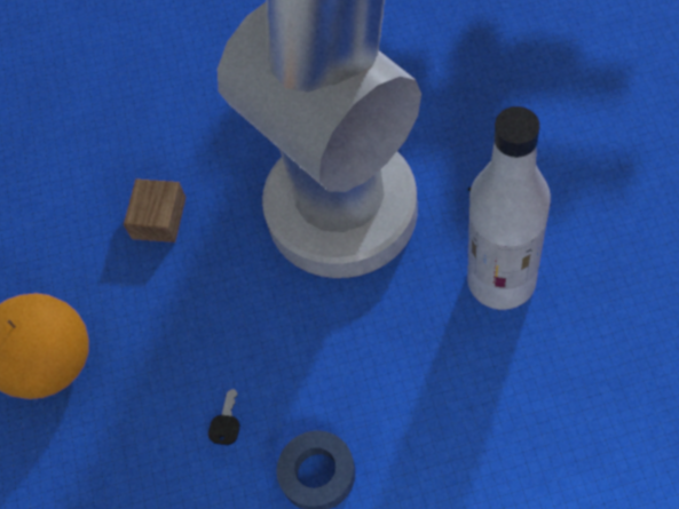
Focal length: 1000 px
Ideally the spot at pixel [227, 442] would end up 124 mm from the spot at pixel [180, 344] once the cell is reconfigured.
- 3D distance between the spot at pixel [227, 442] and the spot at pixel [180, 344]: 98 mm
